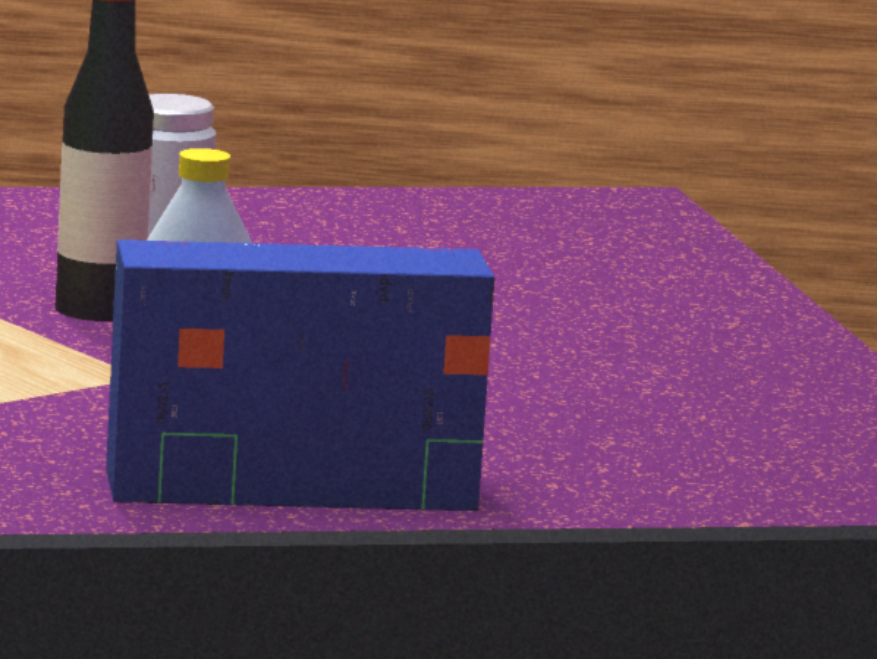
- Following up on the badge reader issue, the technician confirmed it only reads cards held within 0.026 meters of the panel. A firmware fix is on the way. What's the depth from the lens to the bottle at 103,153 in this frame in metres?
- 2.91 meters
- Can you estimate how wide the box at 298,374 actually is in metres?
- 0.15 meters
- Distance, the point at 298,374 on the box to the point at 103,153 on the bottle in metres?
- 0.39 meters
